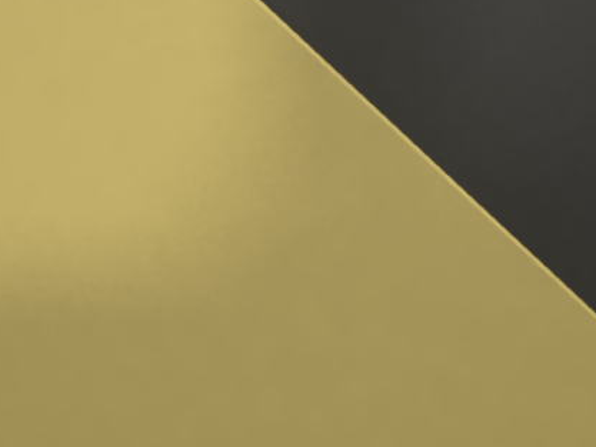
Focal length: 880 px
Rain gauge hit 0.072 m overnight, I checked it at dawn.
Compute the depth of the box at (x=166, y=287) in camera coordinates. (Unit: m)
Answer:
0.16
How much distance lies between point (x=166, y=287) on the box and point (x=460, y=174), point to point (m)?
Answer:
0.069
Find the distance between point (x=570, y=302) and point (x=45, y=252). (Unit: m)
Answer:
0.097
